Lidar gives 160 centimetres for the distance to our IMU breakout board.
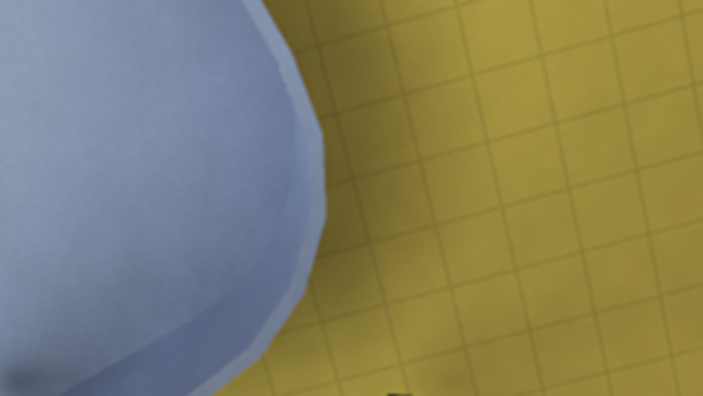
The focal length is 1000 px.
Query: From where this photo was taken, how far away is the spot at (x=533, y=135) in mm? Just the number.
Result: 179
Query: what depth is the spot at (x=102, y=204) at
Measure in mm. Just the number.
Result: 169
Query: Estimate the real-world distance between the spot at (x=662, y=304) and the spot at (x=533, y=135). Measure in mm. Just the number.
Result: 40
